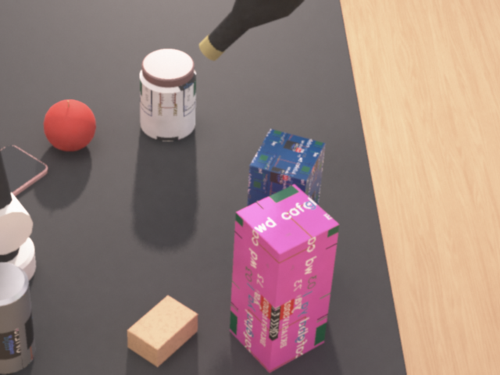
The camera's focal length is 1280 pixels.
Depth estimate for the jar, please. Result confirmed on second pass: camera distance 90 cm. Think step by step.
Distance = 90.0 cm (given)
Answer: 90.0 cm
